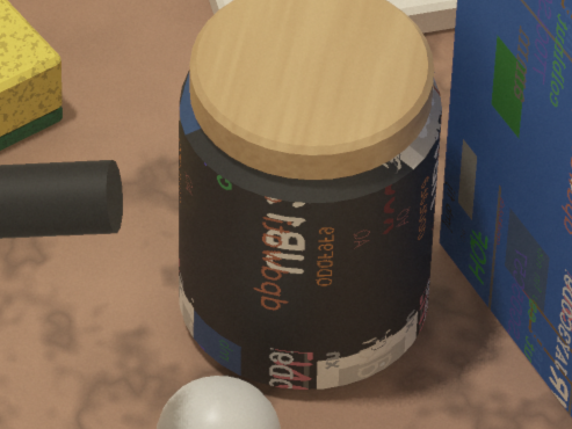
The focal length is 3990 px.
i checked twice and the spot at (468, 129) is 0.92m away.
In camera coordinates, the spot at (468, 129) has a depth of 0.92m.
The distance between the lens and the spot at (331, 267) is 0.89m.
